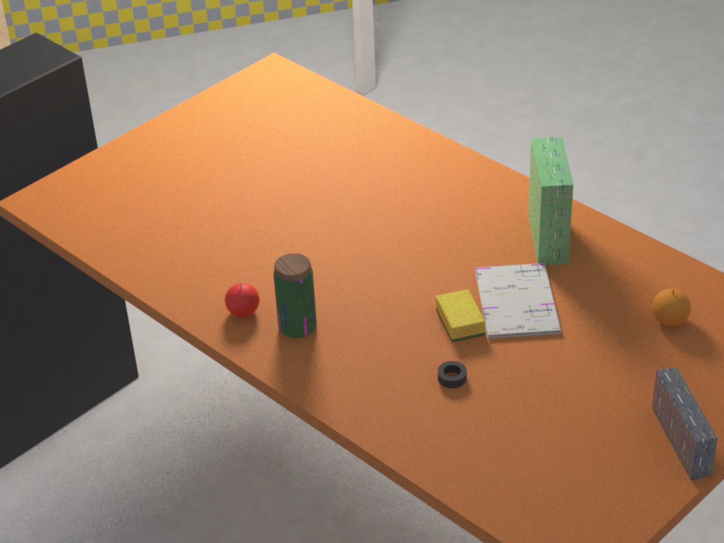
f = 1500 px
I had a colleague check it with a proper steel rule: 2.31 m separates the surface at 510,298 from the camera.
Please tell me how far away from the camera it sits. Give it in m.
2.31 m
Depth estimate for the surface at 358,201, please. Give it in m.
2.53 m
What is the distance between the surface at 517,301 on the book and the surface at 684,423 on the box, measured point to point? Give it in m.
0.39 m
